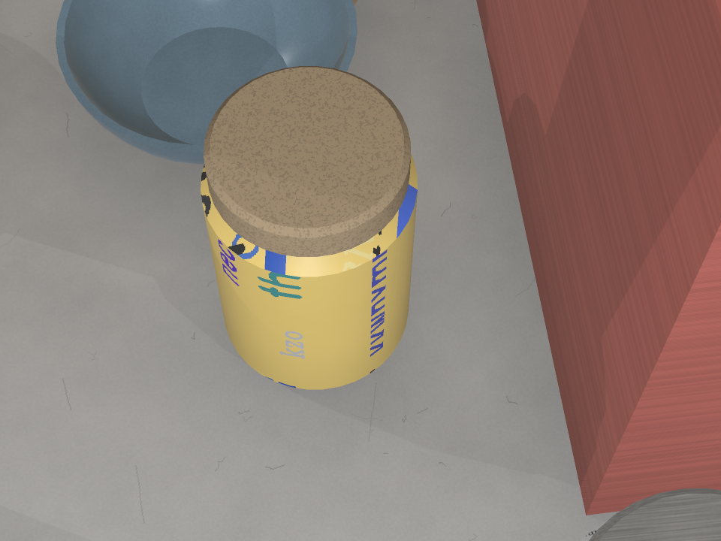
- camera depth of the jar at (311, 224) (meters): 0.37
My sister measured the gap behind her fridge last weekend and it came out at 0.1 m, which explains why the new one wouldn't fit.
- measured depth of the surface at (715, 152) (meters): 0.28
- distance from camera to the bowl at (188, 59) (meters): 0.53
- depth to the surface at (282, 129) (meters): 0.39
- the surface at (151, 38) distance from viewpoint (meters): 0.53
